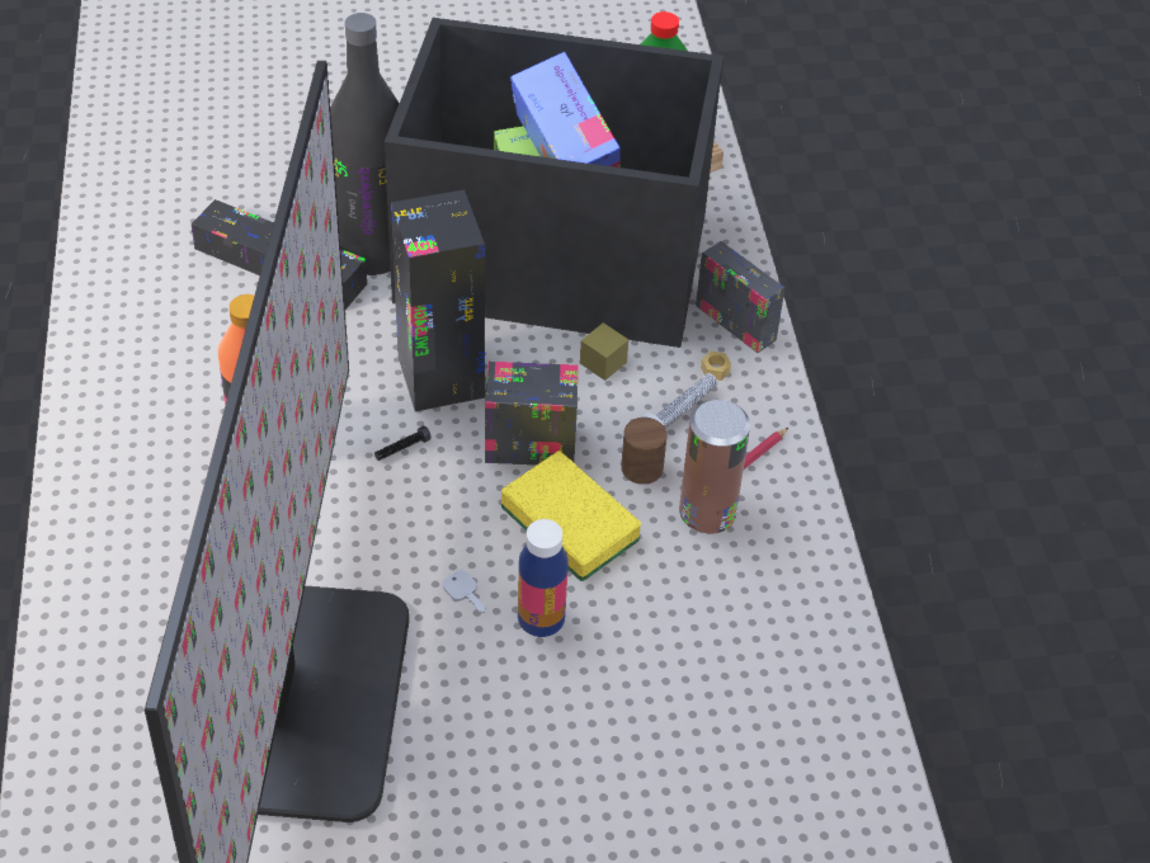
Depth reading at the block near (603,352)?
About 1.82 m

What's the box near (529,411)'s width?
About 0.08 m

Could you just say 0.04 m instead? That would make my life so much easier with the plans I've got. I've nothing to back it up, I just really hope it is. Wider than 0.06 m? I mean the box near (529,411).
Yep

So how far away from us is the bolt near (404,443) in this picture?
About 1.76 m

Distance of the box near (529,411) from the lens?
About 1.7 m

